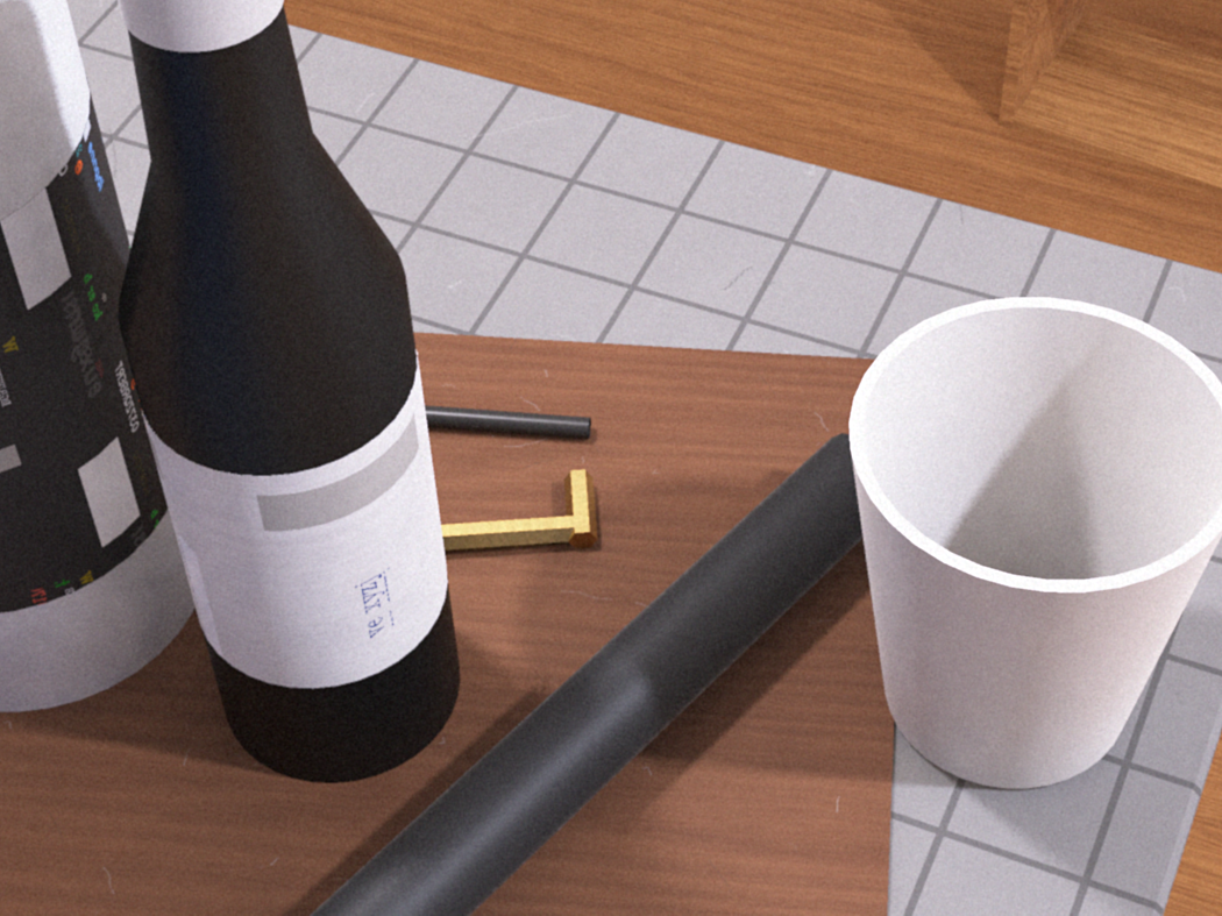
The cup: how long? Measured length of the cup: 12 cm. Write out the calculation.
Physical size ≈ 12.0 cm (from the question)
Answer: 12.0 cm
